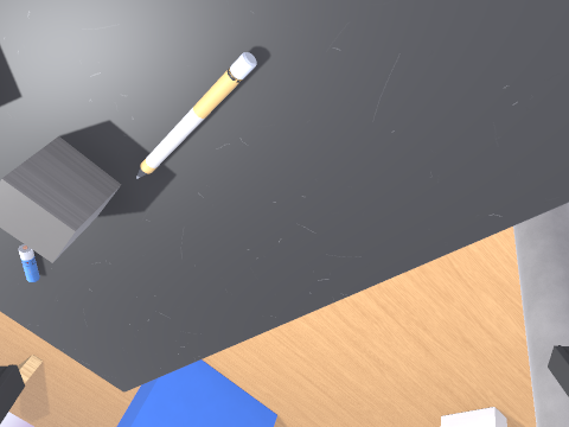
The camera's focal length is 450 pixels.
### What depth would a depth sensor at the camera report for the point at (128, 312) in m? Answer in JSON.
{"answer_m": 0.427}

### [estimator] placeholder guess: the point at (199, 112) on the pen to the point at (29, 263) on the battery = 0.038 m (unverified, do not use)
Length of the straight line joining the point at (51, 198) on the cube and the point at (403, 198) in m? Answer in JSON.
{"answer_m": 0.212}

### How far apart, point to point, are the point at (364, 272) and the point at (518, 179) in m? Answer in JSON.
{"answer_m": 0.115}

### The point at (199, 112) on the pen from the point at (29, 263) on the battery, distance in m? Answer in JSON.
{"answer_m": 0.26}

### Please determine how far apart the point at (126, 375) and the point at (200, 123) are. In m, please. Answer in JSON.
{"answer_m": 0.377}

